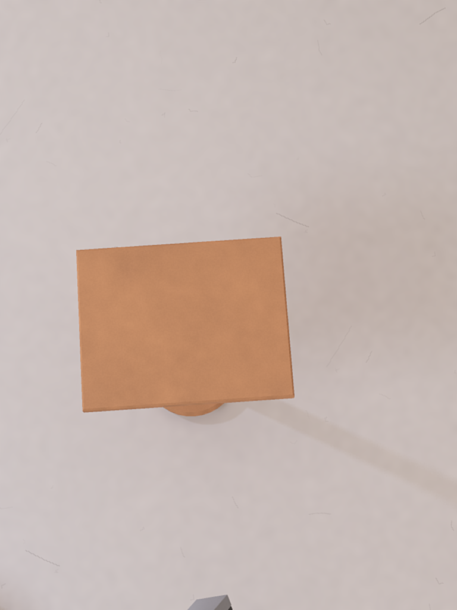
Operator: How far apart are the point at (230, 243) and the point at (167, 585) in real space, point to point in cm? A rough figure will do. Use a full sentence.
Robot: Going straight from the point at (230, 243) to the point at (167, 585) covers 24 centimeters.
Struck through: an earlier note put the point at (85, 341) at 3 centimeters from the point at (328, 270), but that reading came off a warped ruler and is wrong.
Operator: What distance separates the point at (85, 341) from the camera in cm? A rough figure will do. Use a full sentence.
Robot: The point at (85, 341) is at a depth of 61 centimeters.
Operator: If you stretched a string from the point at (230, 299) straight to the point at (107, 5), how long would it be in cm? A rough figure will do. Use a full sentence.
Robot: Taking depth into account, the point at (230, 299) and the point at (107, 5) are 31 centimeters apart.
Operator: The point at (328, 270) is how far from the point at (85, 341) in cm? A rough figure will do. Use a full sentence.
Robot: The vector from the point at (85, 341) to the point at (328, 270) has a length of 22 centimeters.
